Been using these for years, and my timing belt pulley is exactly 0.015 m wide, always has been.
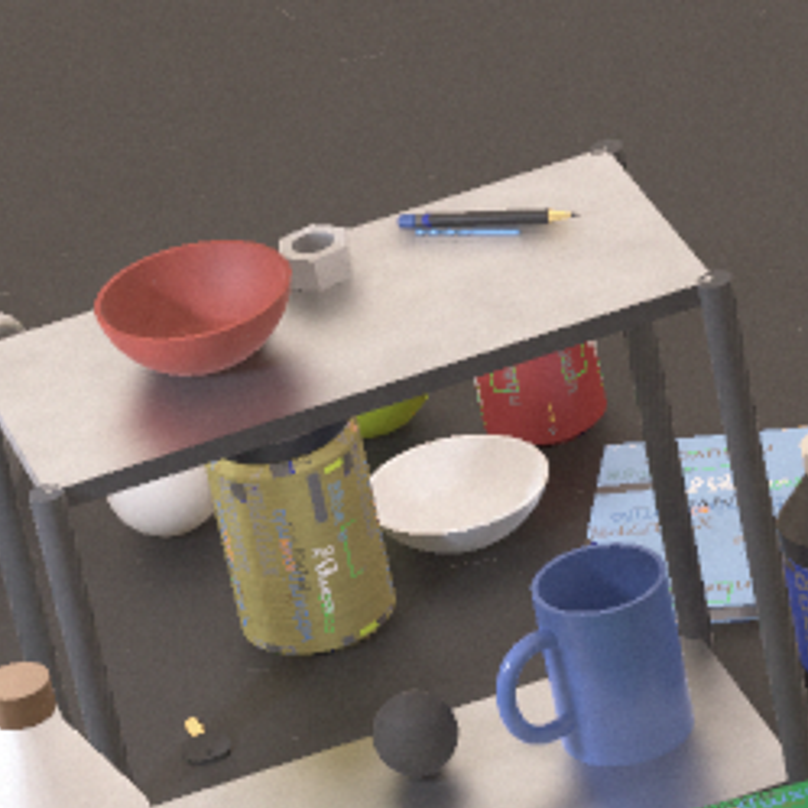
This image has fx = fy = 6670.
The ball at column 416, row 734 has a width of 0.04 m.
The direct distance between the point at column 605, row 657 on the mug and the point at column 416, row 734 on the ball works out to 0.1 m.
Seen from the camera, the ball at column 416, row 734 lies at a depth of 3.28 m.
